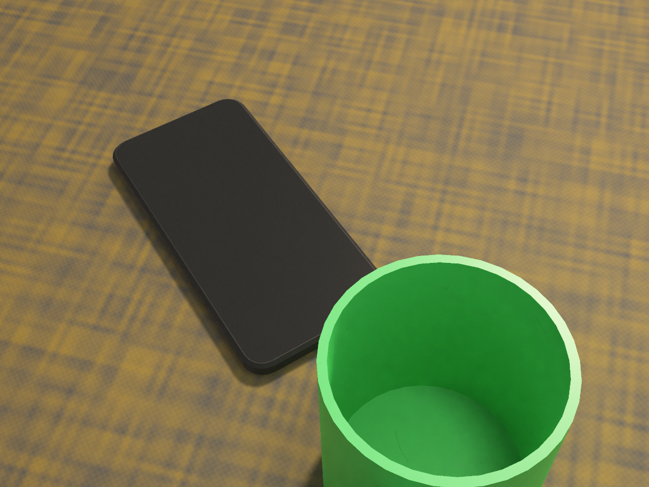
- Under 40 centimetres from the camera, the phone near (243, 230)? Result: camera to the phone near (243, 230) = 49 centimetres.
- No.
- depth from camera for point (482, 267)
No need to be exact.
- 35 centimetres.
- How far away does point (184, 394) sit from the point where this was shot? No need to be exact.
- 44 centimetres.
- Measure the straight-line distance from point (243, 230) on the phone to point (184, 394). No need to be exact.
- 10 centimetres.
